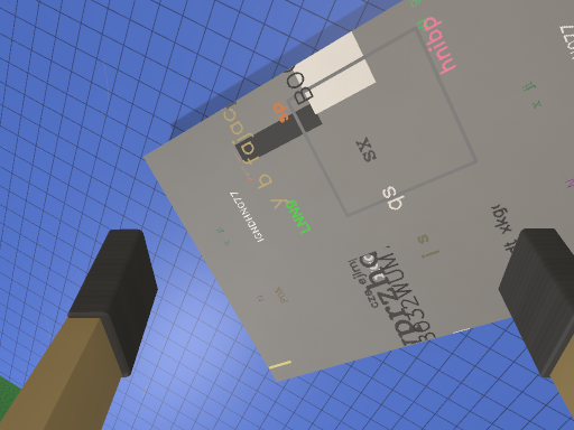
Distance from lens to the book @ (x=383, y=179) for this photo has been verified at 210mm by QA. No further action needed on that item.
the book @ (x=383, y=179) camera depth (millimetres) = 210
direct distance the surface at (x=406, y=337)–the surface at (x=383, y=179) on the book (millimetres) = 84
